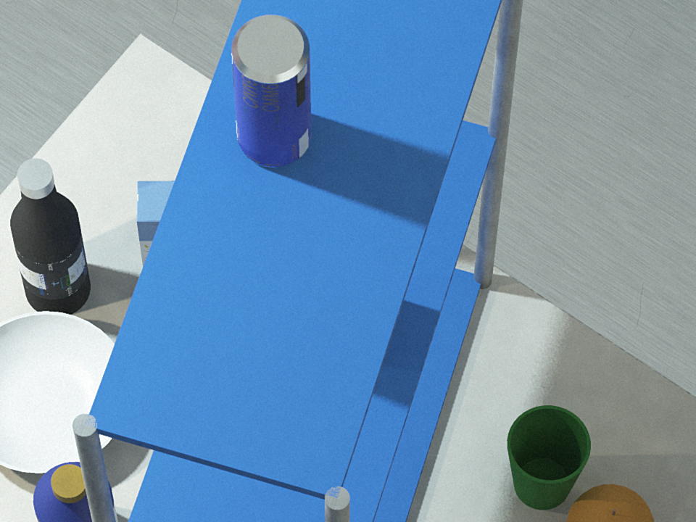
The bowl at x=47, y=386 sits 2.73 m from the camera.
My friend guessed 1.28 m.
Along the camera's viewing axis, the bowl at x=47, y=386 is 2.73 m out.
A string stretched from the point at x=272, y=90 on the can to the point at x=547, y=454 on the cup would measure 0.73 m.
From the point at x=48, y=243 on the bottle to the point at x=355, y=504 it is 0.42 m.
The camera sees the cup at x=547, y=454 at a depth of 2.7 m.
